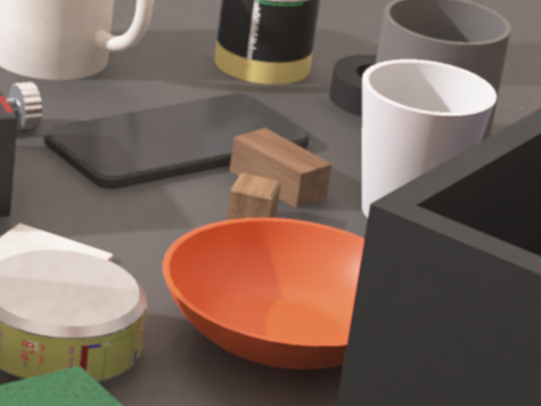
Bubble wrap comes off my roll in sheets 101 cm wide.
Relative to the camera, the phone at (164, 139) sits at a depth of 129 cm.
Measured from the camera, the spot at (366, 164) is 123 cm away.
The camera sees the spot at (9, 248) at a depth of 115 cm.
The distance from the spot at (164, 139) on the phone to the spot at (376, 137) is 14 cm.
